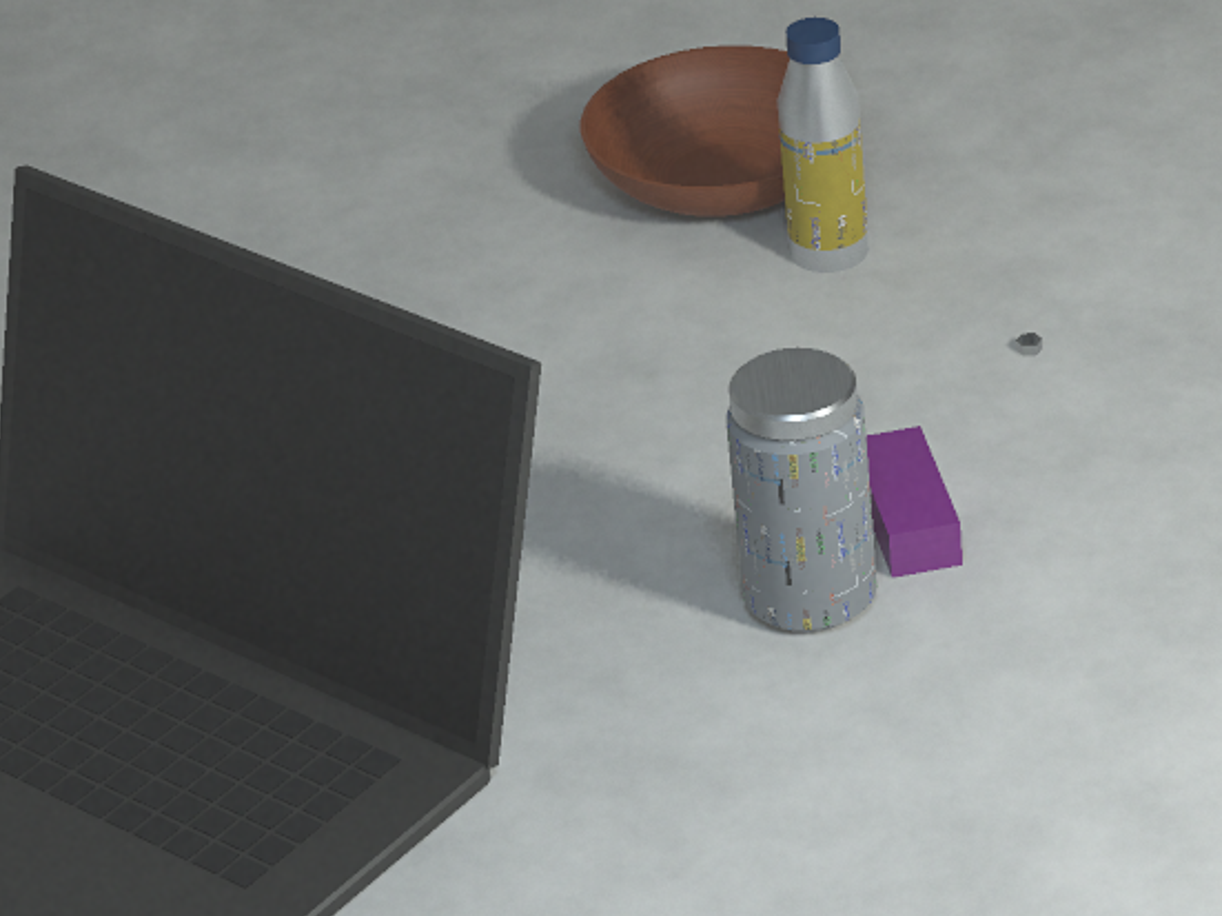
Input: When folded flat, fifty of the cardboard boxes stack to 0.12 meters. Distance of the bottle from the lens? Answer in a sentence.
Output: Relative to the camera, the bottle sits at a depth of 2.42 meters.
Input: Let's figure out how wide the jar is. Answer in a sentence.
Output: Measured across, the jar comes to 0.07 meters.
